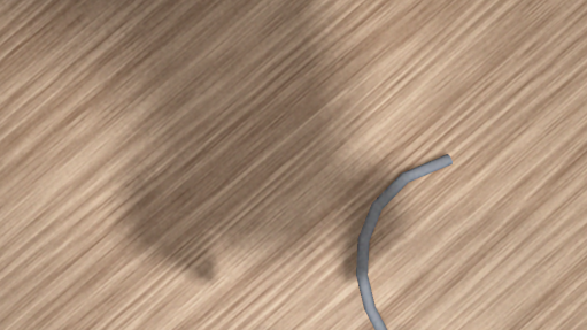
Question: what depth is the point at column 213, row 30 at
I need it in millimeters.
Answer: 201 mm

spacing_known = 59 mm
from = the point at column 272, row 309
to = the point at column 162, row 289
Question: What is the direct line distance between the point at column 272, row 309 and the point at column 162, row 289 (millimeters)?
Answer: 59 mm

